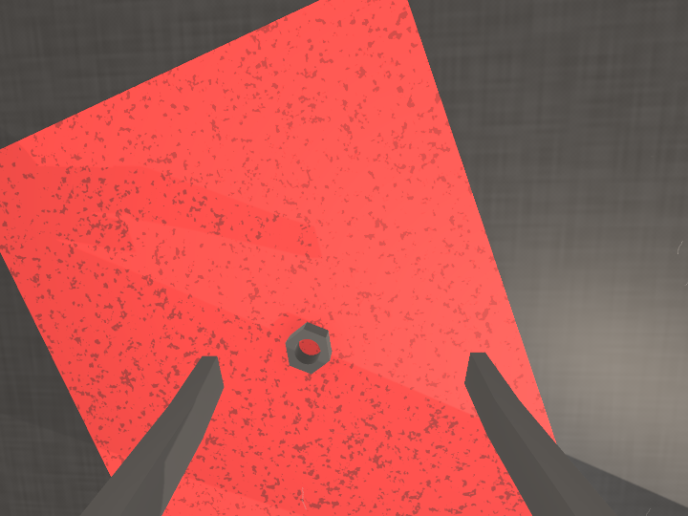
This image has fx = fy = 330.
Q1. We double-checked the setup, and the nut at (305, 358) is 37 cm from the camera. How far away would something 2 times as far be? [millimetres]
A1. 740

